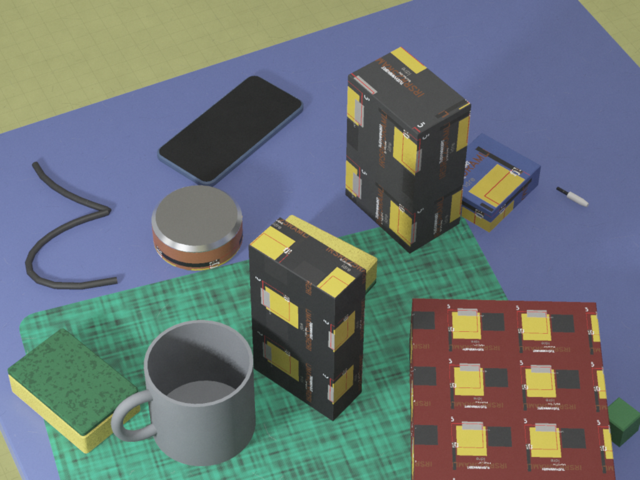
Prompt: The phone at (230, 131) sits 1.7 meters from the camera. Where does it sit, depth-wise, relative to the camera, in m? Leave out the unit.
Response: 1.7

